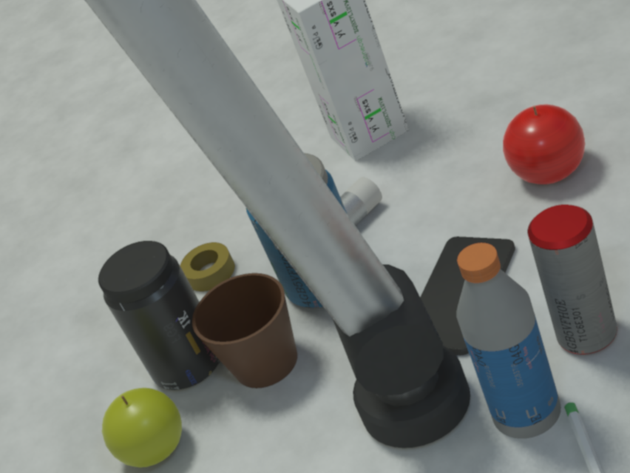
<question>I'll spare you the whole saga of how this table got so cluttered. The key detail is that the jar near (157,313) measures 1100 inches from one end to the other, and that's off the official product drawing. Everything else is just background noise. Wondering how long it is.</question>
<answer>I think there's been a mix-up: it looks like 5.9 inches, not 1100 inches.</answer>
